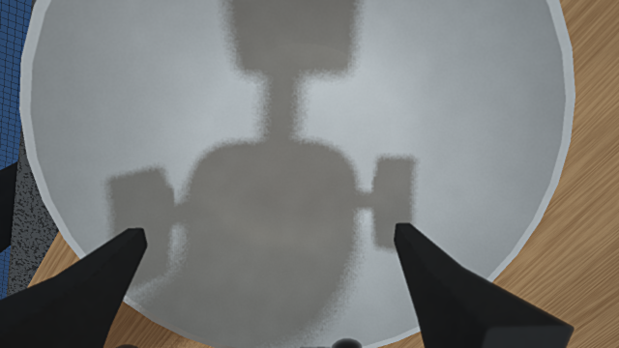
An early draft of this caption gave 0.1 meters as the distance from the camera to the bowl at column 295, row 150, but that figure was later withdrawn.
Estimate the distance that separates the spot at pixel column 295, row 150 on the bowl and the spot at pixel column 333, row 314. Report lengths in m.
0.076
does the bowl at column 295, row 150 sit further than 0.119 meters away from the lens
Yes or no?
Yes
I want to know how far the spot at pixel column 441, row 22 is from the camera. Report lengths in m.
0.125
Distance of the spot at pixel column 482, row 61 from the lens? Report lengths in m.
0.126
